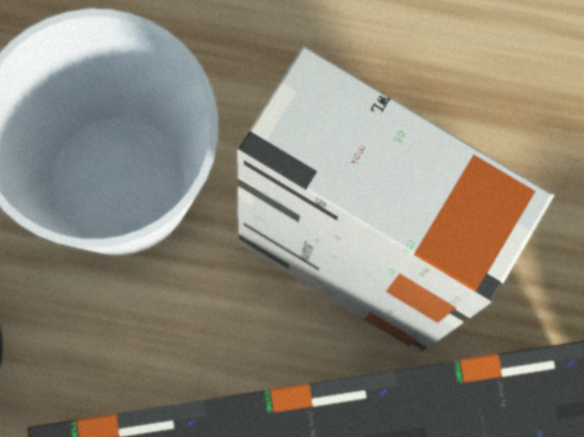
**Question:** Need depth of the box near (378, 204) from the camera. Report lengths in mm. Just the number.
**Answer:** 432

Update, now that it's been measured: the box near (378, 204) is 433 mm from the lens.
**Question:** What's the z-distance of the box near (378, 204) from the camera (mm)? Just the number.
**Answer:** 433

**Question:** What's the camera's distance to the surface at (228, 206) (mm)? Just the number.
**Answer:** 611

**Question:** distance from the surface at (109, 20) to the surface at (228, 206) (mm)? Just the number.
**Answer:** 117

